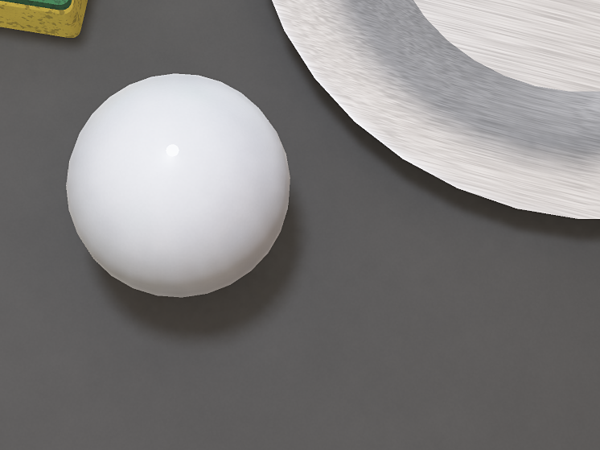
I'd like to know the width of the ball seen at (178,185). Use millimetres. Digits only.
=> 63
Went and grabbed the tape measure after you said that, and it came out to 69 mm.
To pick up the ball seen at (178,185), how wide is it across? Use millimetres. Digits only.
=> 69
